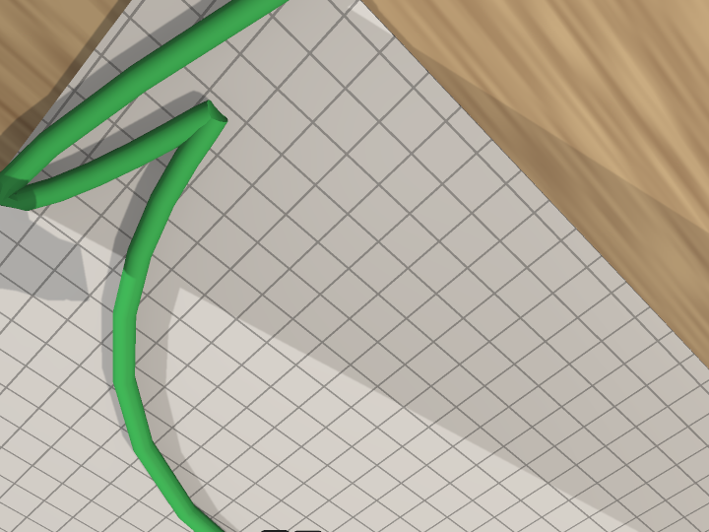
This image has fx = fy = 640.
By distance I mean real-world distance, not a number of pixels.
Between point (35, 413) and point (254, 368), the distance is 75 millimeters.
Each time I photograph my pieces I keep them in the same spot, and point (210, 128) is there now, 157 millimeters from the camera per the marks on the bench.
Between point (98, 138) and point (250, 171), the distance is 40 millimeters.
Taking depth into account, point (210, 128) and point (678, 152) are 122 millimeters apart.
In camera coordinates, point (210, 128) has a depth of 157 millimeters.
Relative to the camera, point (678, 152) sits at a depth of 168 millimeters.
